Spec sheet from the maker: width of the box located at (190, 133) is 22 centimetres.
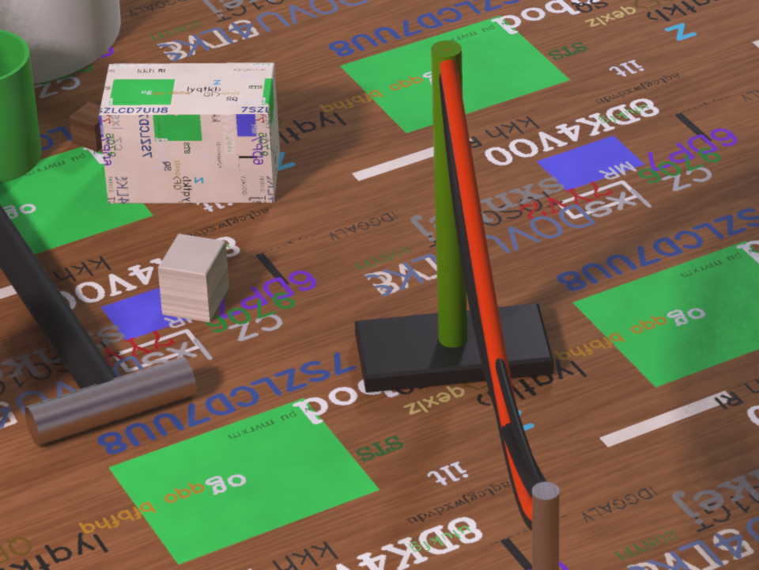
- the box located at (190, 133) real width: 22 centimetres
